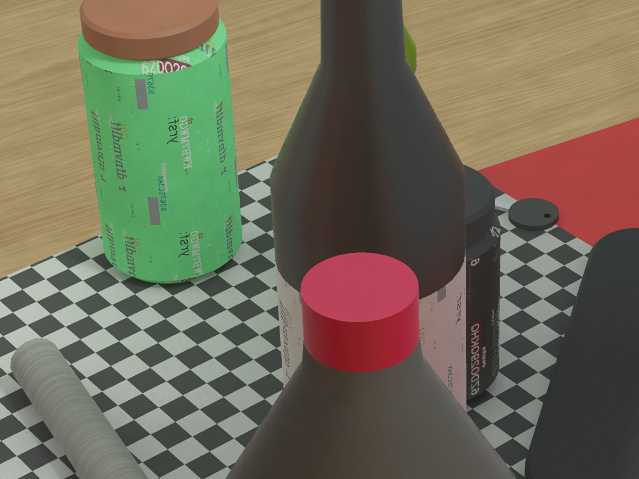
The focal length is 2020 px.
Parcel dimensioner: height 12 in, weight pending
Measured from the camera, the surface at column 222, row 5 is 122 in away.
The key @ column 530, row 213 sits 43 in from the camera.
